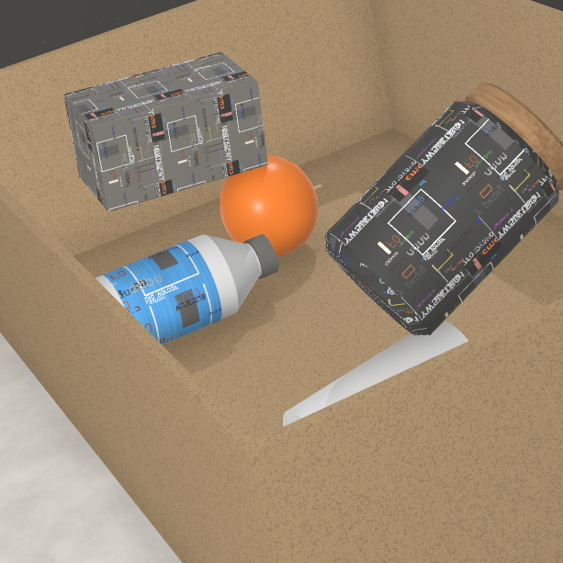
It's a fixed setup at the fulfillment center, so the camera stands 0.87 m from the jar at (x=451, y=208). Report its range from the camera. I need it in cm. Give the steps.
Depth ≈ 87.0 cm (given)
There's nothing to calculate: the depth is 87.0 cm.
